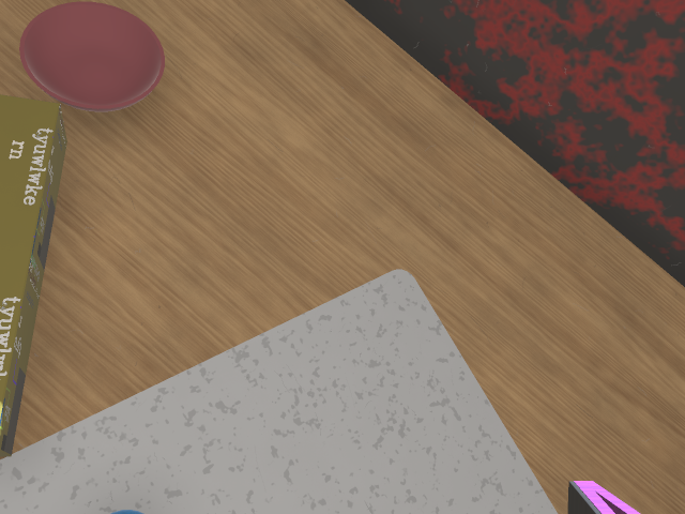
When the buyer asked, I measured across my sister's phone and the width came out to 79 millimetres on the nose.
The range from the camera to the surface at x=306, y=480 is 402 millimetres.
